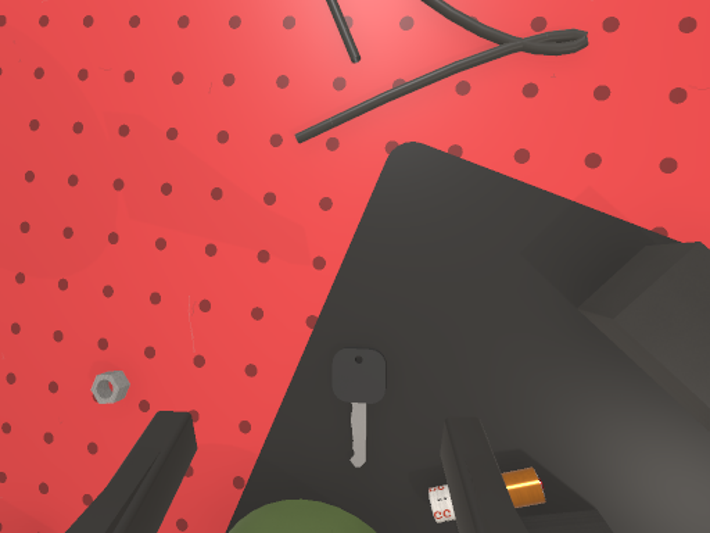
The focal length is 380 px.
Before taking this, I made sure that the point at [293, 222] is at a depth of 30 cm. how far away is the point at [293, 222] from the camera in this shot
30 cm
